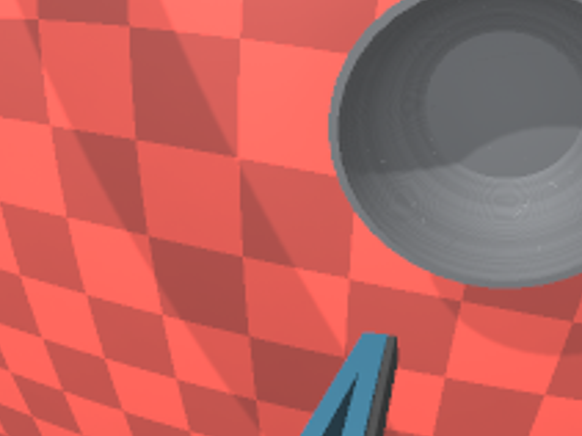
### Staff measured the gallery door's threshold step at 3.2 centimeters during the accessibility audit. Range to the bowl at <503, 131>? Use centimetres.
approximately 19.6 centimeters

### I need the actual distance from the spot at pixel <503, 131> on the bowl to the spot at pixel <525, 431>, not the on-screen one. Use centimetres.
approximately 16.5 centimeters

